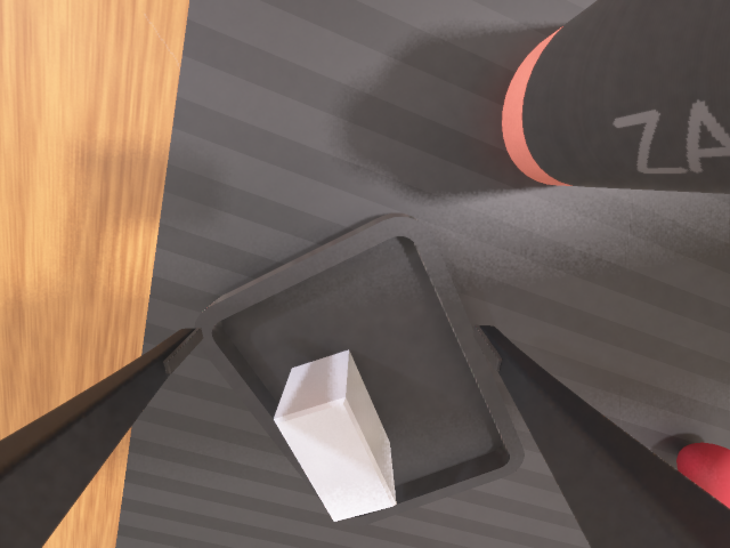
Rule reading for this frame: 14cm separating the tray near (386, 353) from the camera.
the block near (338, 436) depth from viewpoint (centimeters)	11
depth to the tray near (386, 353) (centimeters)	14
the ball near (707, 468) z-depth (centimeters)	15
